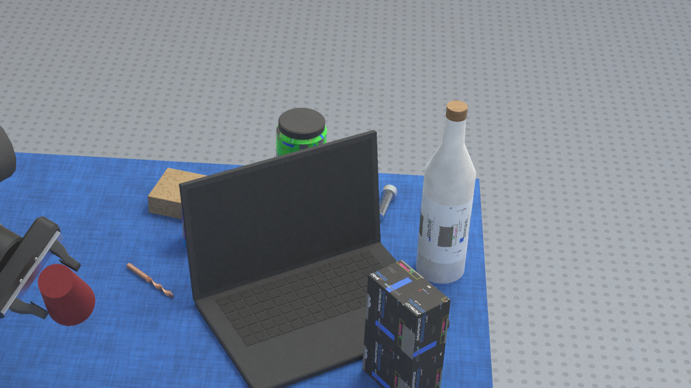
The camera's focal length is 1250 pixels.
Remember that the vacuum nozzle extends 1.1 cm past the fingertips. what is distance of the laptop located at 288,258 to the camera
around 191 cm
